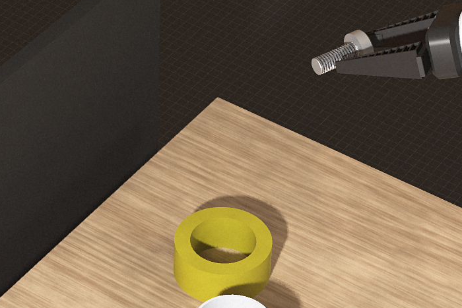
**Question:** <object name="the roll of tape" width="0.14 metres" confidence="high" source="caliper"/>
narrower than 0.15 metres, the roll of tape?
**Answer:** yes

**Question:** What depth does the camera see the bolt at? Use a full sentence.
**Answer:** In camera coordinates, the bolt has a depth of 2.72 metres.

